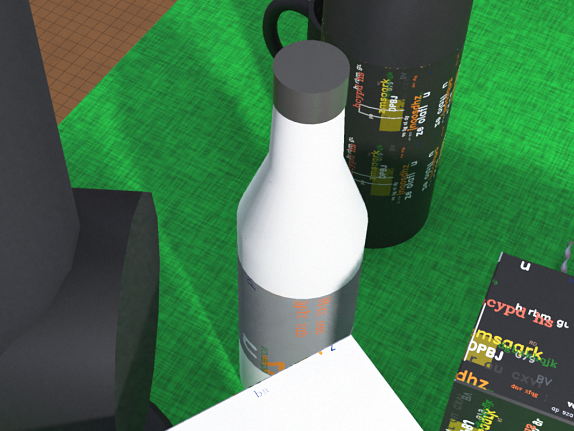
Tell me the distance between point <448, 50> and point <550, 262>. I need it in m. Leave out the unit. 0.176
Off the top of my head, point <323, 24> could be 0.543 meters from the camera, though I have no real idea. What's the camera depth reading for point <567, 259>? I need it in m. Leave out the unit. 0.633
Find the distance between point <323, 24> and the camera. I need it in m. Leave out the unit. 0.544
